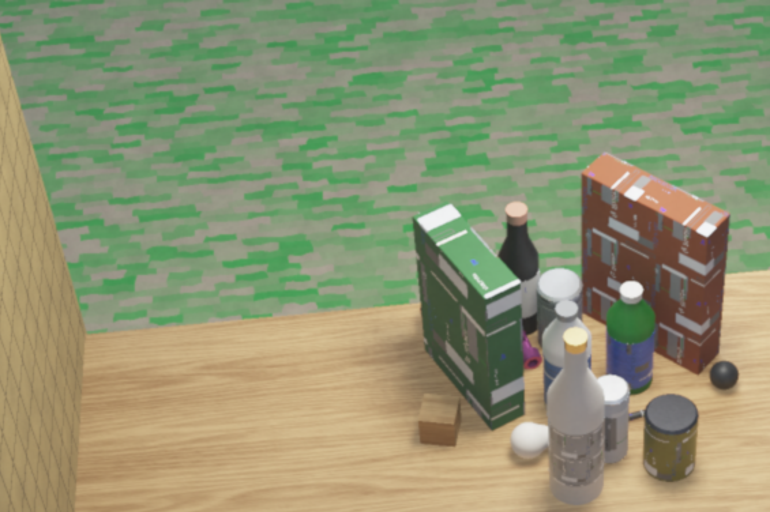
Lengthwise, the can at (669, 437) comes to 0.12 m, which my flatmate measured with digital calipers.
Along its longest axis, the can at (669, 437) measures 0.12 m.
